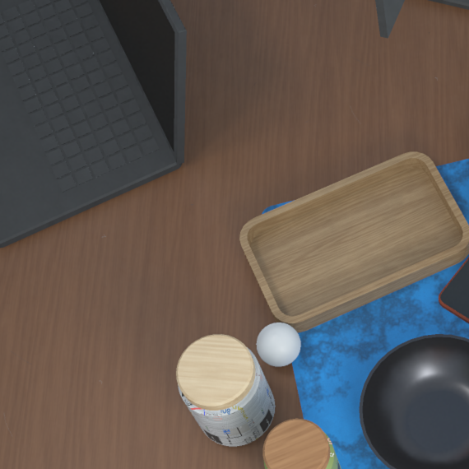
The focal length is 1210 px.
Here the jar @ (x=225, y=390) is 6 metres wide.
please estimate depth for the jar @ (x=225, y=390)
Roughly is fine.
1.06 metres.
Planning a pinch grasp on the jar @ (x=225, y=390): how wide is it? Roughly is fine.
I think there's been a mix-up: it looks like 0.07 metres, not 6 metres.
